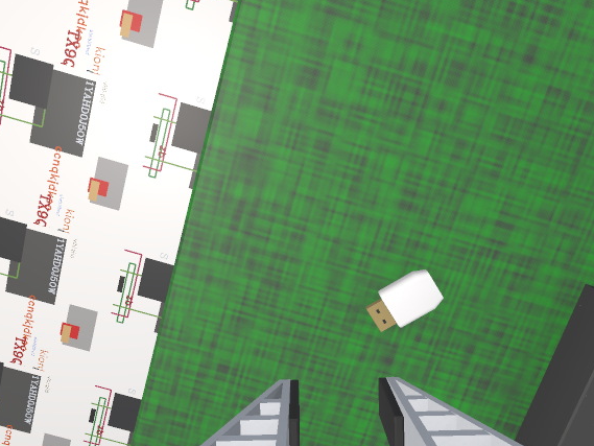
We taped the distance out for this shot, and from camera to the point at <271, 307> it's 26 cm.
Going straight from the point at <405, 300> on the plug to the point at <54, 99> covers 111 cm.
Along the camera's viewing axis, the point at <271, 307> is 26 cm out.
